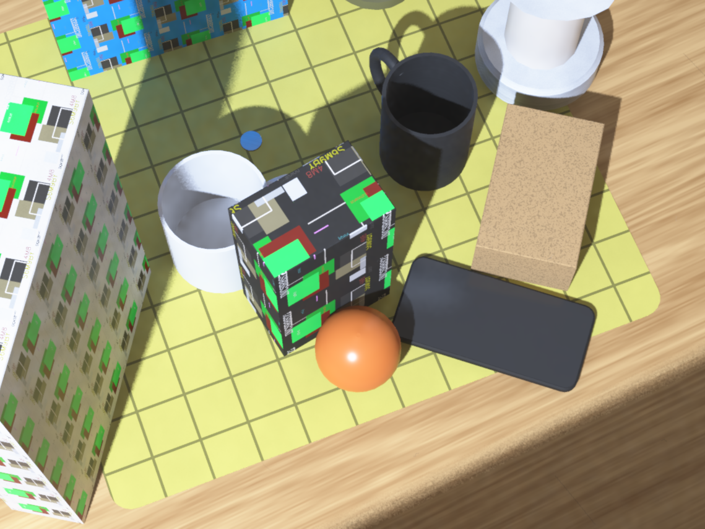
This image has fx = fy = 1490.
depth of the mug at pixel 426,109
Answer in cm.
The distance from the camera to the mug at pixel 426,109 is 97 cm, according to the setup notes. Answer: 97 cm.
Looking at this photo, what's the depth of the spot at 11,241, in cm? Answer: 67.9 cm.
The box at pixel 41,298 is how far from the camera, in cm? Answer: 69.4 cm.
